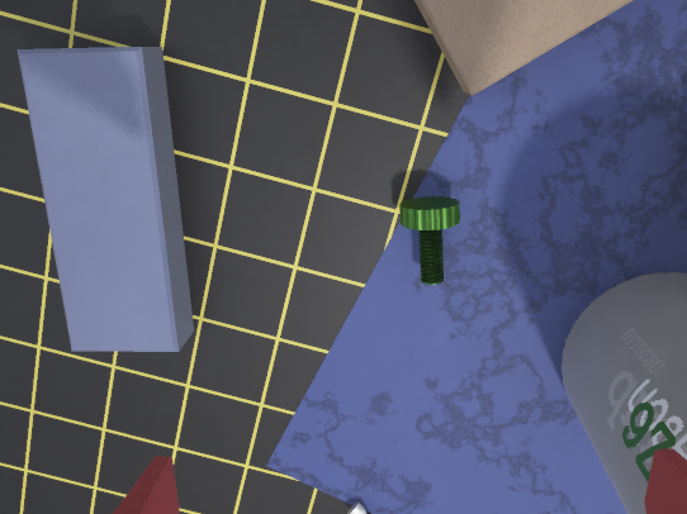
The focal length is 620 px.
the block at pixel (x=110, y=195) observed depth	19.6 centimeters
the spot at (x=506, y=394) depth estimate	22.8 centimeters
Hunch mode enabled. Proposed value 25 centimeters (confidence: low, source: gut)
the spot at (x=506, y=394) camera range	22.8 centimeters
